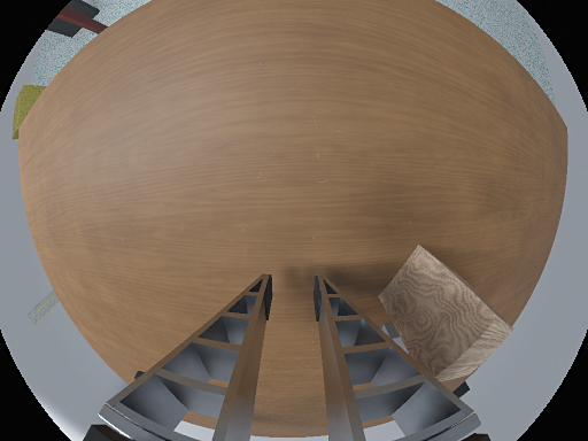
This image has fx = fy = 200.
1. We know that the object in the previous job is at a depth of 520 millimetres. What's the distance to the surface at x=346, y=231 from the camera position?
Approximately 120 millimetres.
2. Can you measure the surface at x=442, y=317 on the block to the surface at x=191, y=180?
Approximately 170 millimetres.
